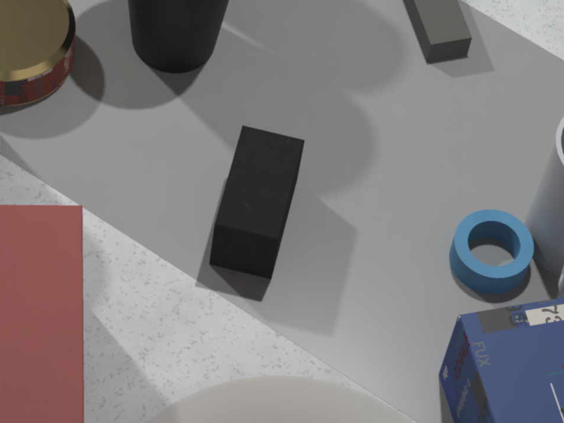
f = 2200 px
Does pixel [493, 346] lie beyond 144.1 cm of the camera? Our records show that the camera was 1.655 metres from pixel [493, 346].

yes

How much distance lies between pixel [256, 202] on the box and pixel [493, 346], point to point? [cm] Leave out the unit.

22.8

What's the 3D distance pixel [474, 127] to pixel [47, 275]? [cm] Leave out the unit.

45.1

